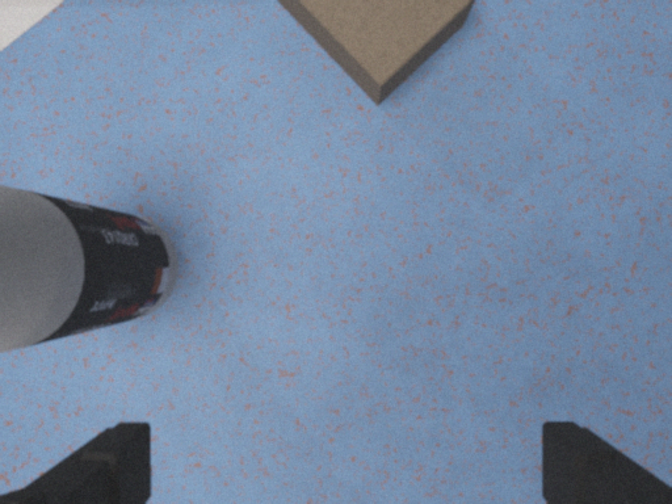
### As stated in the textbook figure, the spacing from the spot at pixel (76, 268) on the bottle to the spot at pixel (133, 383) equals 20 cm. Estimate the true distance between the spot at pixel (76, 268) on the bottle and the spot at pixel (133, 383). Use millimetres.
200 mm

